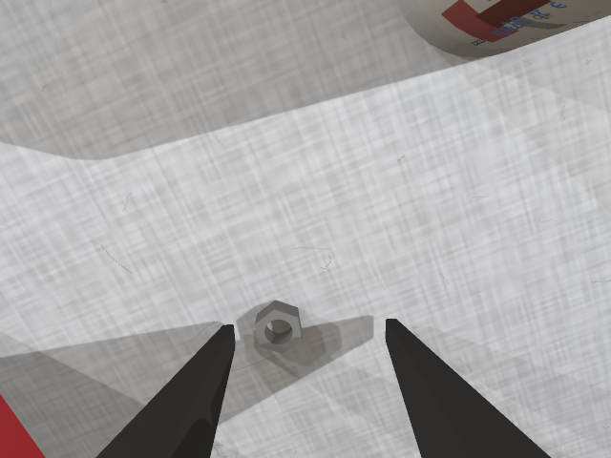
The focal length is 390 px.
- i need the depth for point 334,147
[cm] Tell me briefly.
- I'd say 13.6 centimetres.
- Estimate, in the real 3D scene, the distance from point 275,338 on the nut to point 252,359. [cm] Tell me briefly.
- Estimated: 1.6 centimetres.
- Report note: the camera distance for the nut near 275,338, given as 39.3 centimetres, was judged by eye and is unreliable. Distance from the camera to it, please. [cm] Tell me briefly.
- I'd estimate 14.9 centimetres.
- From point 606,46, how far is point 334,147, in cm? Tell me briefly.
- It's about 9.6 centimetres.
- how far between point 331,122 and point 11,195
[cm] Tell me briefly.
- That's roughly 11.5 centimetres.
